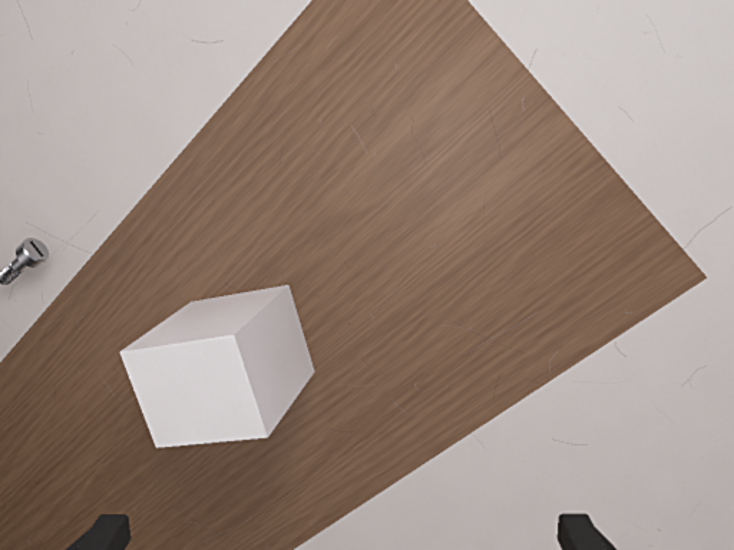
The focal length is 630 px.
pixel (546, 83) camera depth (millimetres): 263
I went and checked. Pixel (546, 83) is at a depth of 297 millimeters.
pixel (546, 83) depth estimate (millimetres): 297
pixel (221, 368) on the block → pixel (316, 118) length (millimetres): 136
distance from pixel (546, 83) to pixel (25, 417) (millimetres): 409
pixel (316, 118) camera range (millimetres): 329
